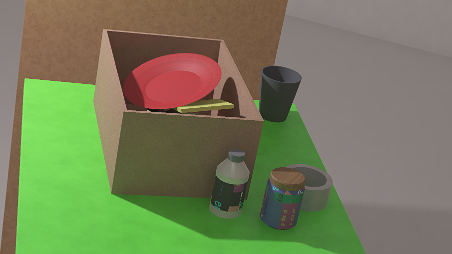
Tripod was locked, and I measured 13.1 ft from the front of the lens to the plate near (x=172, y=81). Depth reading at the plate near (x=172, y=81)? 13.1 ft, as you mentioned.
